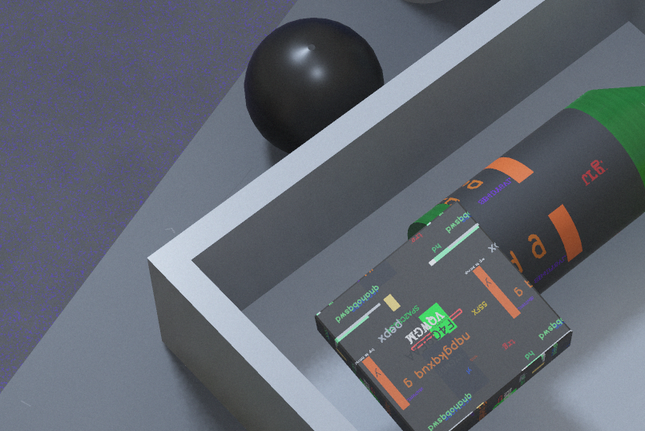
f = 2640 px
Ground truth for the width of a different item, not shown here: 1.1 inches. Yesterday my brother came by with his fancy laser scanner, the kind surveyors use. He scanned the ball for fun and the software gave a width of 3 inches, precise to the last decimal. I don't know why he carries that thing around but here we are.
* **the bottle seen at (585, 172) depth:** 56.9 inches.
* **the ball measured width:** 3 inches.
